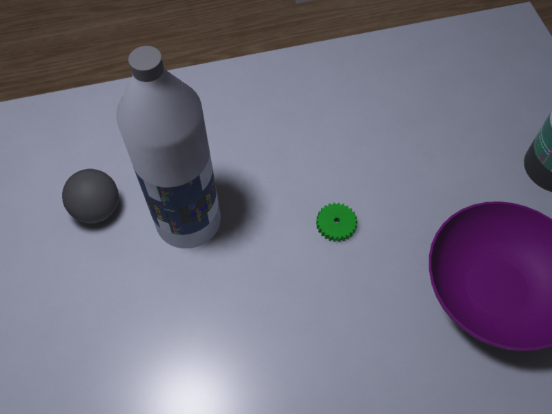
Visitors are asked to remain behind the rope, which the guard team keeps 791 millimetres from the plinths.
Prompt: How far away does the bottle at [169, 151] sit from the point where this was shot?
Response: Roughly 633 millimetres from the viewpoint.

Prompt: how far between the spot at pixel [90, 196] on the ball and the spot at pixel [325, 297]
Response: Estimated: 322 millimetres.

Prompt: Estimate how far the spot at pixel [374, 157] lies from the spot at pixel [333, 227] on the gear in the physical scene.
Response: They're about 134 millimetres apart.

